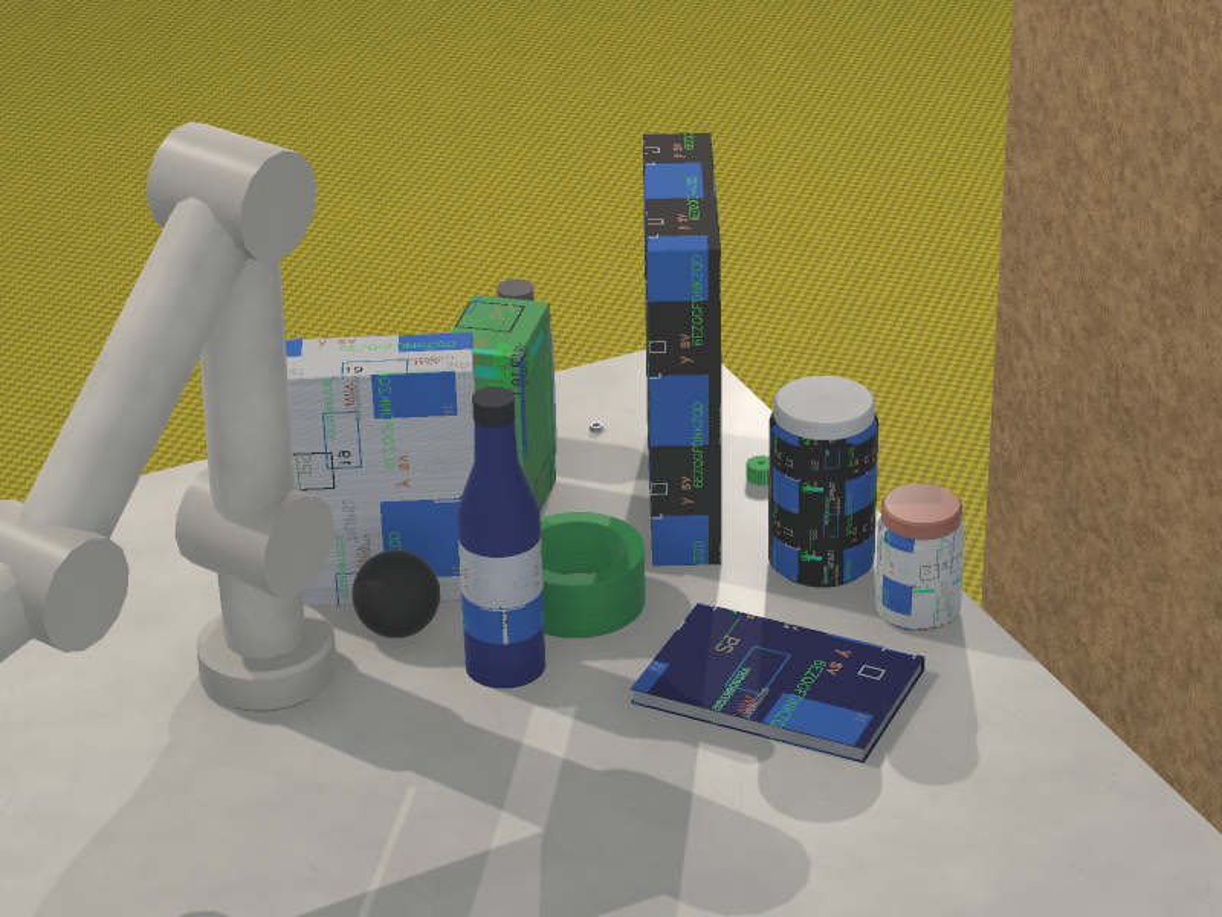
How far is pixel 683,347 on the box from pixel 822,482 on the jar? The distance is about 0.5 feet.
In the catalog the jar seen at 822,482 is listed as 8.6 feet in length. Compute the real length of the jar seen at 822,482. I think there's been a mix-up: it looks like 0.5 feet, not 8.6 feet.
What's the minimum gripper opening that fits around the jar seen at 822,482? It measures about 0.3 feet.
